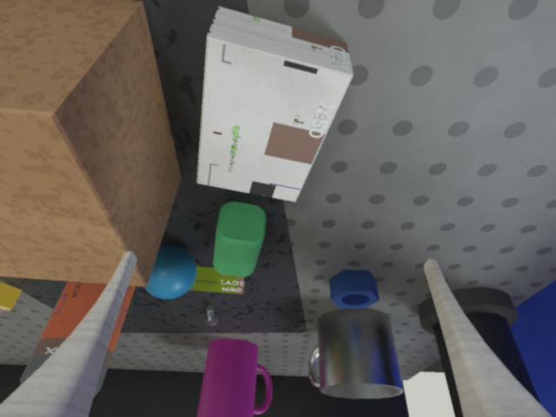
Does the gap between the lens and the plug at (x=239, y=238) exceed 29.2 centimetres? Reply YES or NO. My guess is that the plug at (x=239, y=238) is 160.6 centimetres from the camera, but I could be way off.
NO.
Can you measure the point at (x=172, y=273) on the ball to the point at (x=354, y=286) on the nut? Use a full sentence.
The direct distance between the point at (x=172, y=273) on the ball and the point at (x=354, y=286) on the nut works out to 15.2 centimetres.
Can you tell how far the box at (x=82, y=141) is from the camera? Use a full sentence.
The camera sees the box at (x=82, y=141) at a depth of 9.3 centimetres.
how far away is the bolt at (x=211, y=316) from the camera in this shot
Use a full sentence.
The depth of the bolt at (x=211, y=316) is 36.5 centimetres.
